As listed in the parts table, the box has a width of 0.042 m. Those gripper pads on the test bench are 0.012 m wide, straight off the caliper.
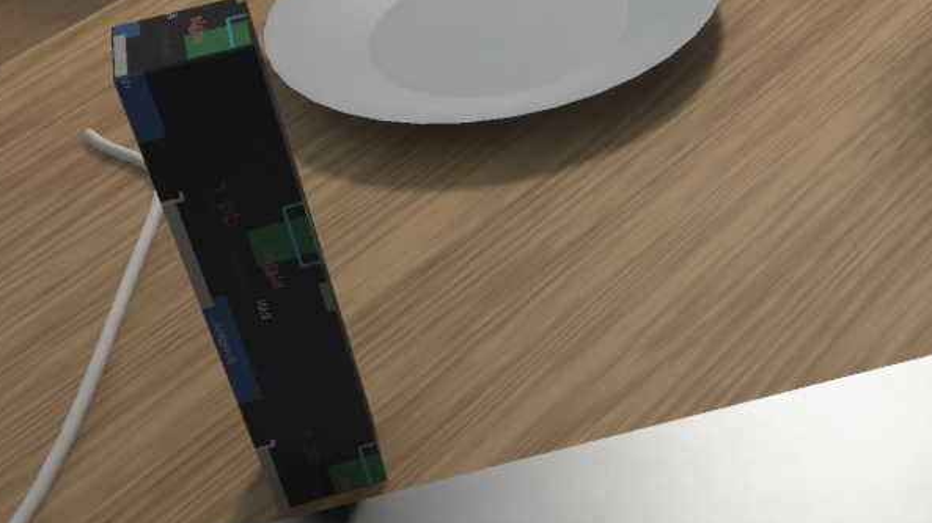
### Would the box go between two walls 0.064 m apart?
yes

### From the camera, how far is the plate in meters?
0.787 m

